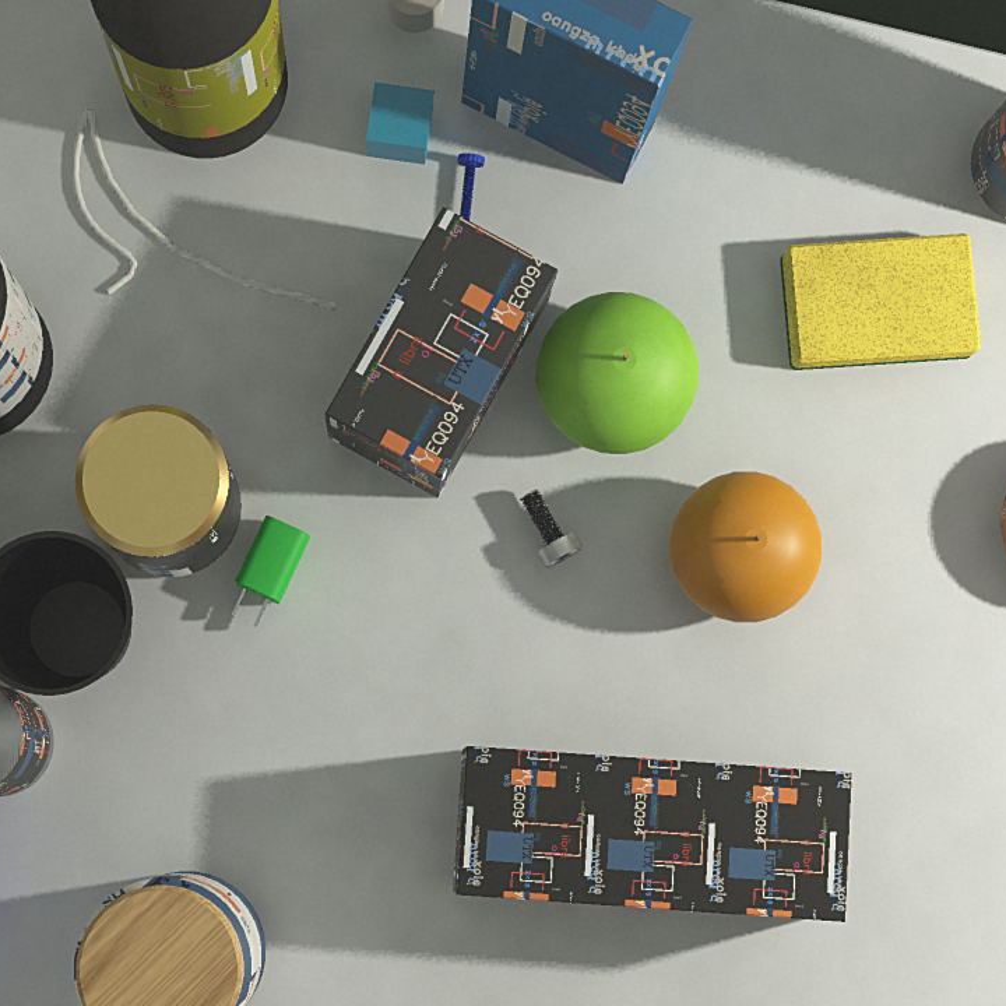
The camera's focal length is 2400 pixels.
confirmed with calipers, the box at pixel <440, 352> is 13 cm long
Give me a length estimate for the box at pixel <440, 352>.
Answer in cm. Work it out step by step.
Real size ~ 13.0 cm (your figure)
No estimate is needed, so the answer is 13.0 cm.
